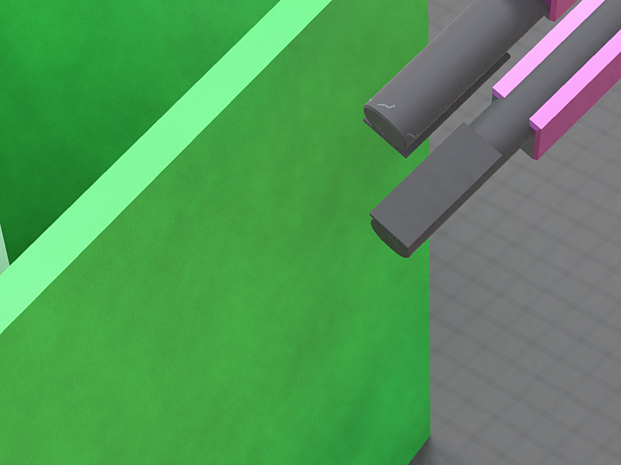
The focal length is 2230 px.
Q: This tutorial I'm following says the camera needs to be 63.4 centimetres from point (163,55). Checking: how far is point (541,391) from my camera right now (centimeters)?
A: 78.2
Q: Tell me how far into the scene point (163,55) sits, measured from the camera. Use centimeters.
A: 70.4
